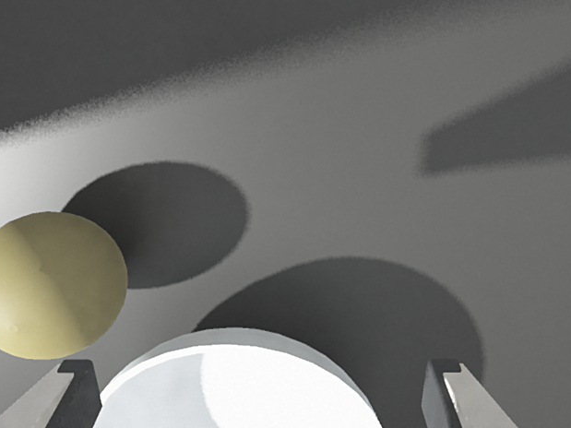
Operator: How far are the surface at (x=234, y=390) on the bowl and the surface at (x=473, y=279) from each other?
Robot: 12.6 centimetres
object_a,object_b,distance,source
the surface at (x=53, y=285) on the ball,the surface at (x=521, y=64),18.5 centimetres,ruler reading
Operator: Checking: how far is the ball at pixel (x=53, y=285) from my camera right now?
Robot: 16.9 centimetres
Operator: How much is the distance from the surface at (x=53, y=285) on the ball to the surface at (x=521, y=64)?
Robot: 18.5 centimetres
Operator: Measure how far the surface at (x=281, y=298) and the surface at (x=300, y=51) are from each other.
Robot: 10.9 centimetres
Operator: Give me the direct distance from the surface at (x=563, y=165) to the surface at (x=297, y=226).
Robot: 11 centimetres
